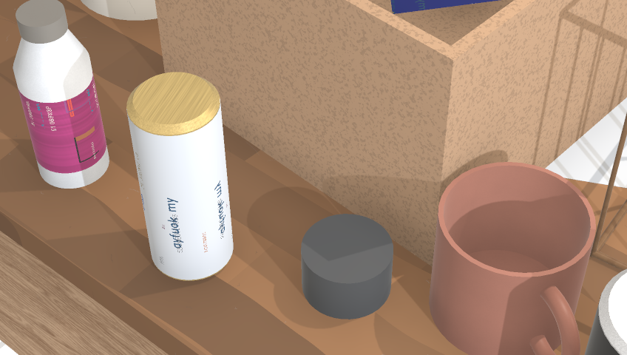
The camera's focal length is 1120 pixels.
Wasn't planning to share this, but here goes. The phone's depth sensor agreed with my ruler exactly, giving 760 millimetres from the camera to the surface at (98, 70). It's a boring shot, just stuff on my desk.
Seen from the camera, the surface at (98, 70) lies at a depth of 760 millimetres.
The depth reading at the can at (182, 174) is 565 millimetres.
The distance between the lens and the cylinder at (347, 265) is 596 millimetres.
